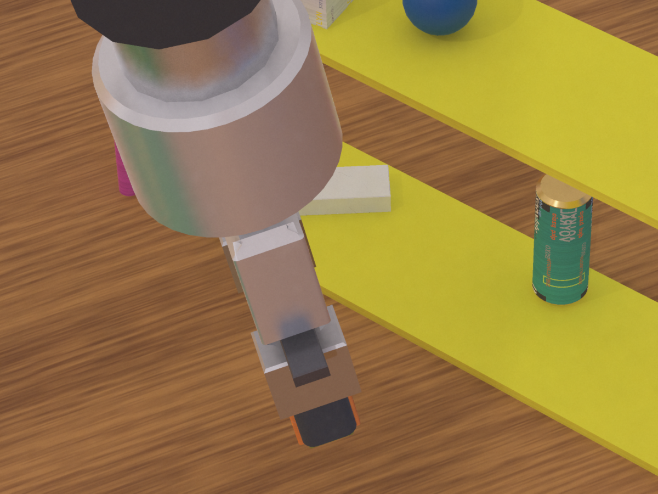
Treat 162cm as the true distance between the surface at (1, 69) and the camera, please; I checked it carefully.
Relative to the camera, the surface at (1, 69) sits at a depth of 162cm.
